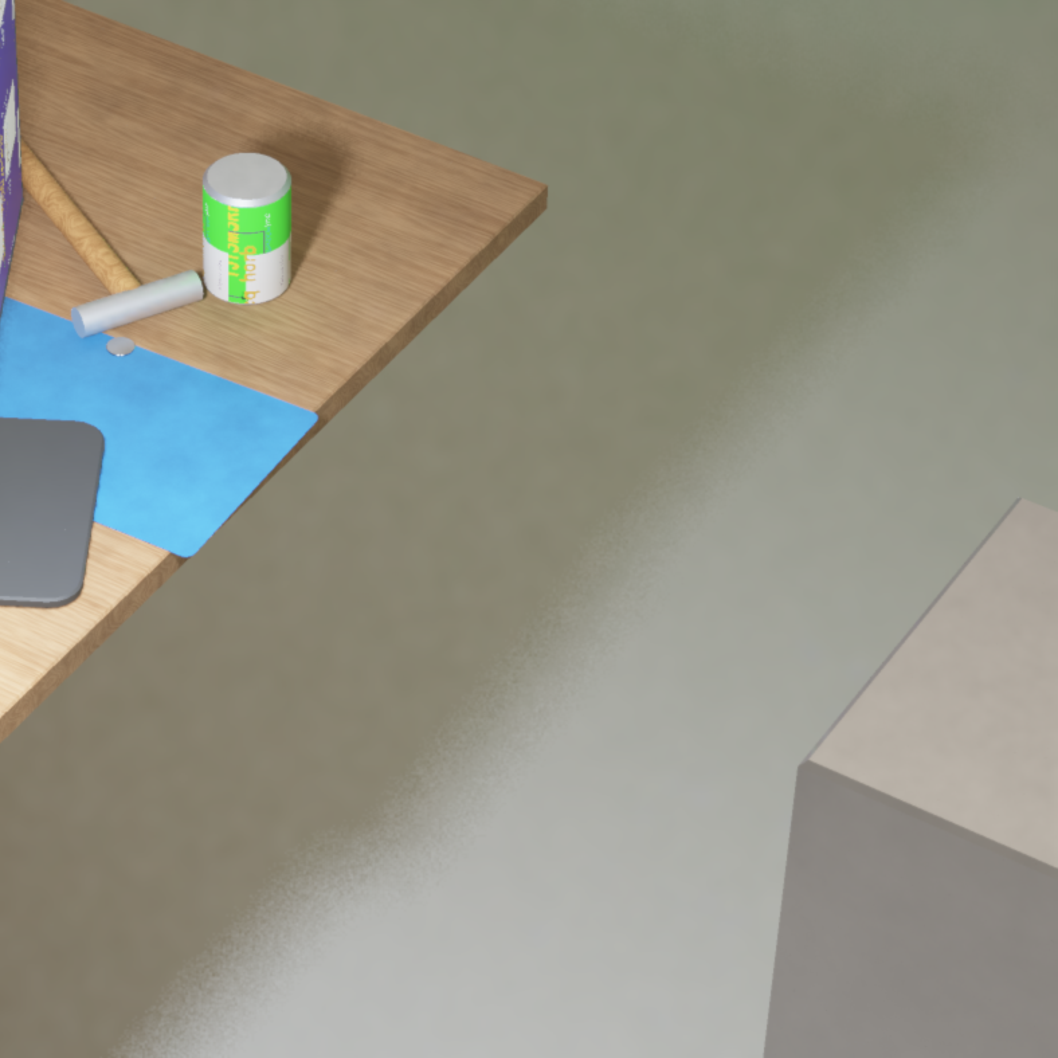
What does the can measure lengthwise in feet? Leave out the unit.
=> 0.4
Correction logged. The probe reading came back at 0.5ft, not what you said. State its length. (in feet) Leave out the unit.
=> 0.5
